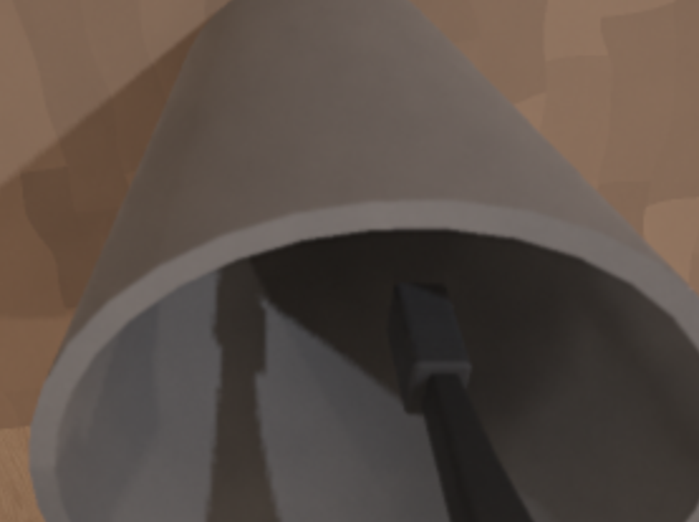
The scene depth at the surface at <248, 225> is 77 mm.
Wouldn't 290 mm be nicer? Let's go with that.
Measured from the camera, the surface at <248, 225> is 77 mm away.
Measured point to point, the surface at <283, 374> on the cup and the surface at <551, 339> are 47 mm apart.
